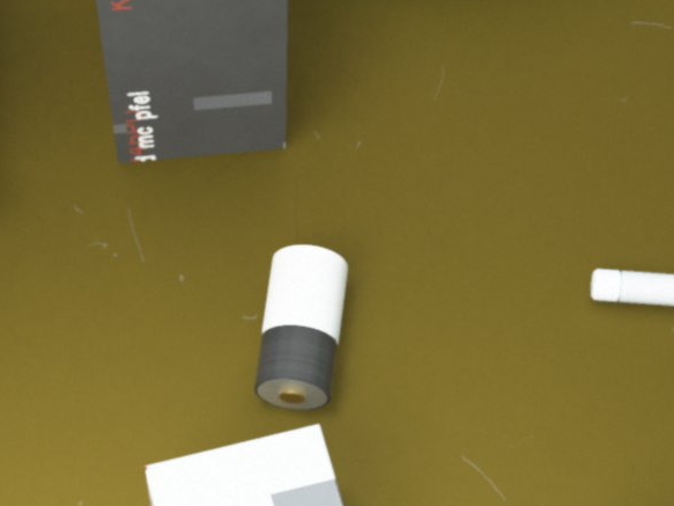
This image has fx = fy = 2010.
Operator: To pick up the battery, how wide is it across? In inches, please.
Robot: About 1 inch.
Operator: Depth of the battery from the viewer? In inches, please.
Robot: About 26.3 inches.
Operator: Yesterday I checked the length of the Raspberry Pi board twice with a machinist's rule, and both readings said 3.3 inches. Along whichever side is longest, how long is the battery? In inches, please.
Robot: About 2.2 inches.
